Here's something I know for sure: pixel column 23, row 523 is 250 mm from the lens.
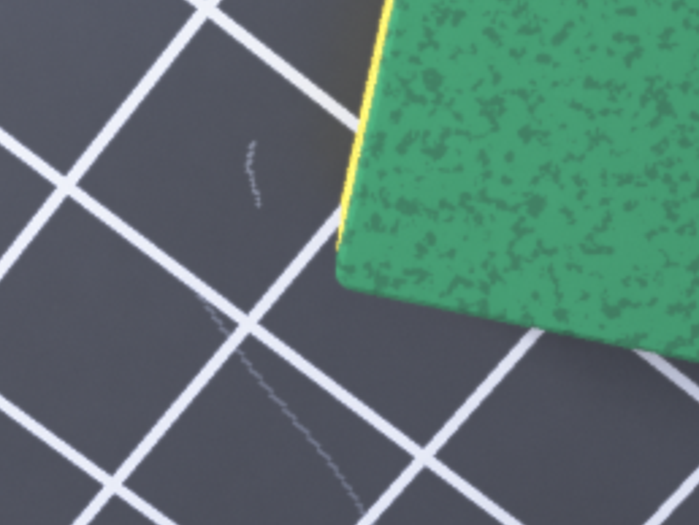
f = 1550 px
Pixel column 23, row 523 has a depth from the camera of 250 mm.
